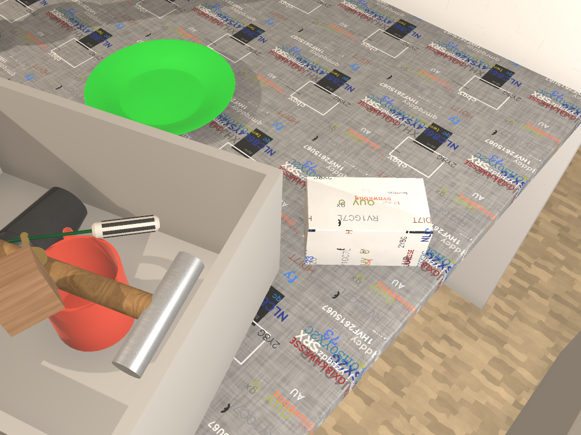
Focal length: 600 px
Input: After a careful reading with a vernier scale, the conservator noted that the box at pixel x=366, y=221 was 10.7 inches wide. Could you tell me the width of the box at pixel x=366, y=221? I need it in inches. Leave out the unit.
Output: 10.7
